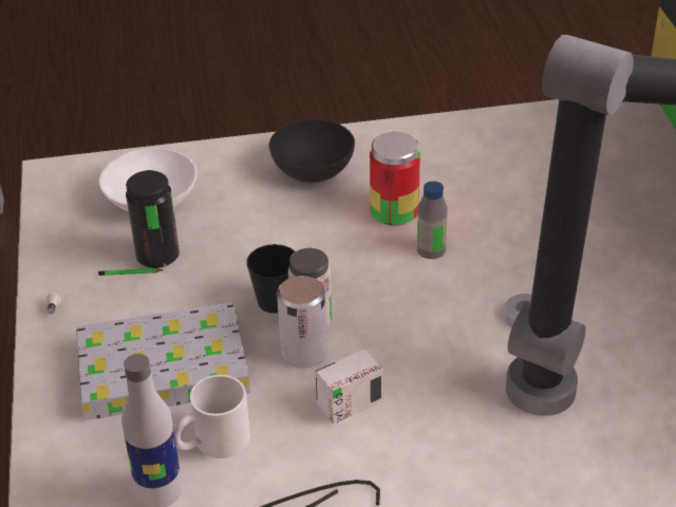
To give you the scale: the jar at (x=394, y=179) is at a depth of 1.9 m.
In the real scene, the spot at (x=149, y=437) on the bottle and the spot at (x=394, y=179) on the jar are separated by 0.6 m, point to point.
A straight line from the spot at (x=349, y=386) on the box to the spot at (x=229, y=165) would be 0.6 m long.
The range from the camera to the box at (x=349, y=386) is 1.6 m.
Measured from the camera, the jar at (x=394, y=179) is 1.9 m away.
